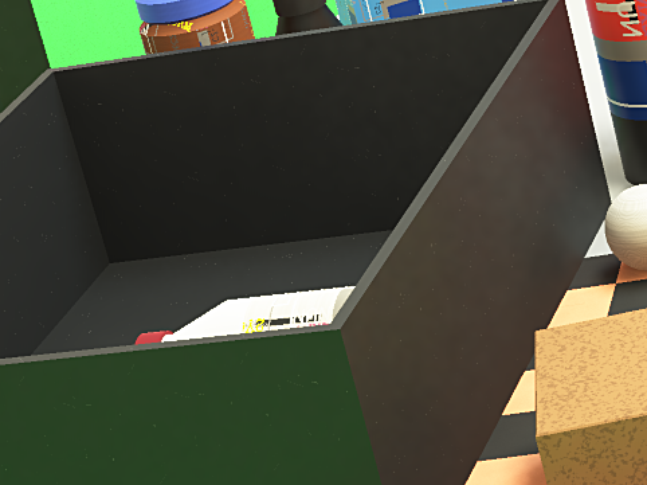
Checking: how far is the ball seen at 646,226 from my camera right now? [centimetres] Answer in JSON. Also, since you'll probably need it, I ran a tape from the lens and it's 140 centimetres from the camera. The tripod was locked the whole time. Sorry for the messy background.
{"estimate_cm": 140}
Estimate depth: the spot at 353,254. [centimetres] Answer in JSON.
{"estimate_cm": 153.6}
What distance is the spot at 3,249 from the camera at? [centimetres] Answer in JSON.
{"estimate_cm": 150.2}
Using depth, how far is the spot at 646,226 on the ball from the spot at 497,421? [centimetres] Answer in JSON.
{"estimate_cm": 14.9}
